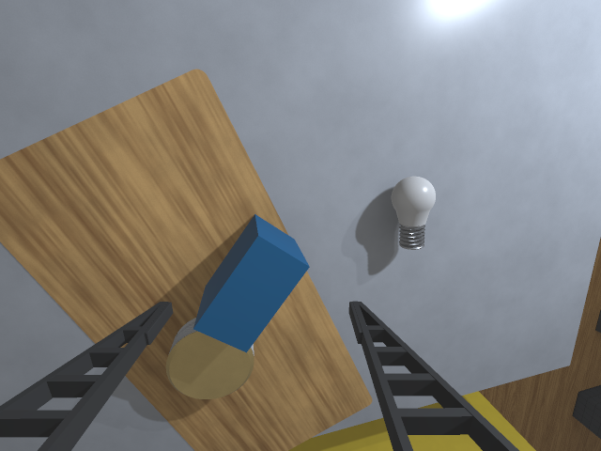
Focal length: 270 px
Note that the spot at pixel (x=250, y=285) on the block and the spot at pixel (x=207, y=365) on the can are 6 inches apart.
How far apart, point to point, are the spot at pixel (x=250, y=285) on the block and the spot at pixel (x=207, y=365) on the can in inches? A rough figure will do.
6 inches

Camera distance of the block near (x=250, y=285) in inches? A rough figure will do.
about 11 inches

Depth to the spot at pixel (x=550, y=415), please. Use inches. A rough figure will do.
about 77 inches

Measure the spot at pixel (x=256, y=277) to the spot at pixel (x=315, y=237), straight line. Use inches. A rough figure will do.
about 5 inches

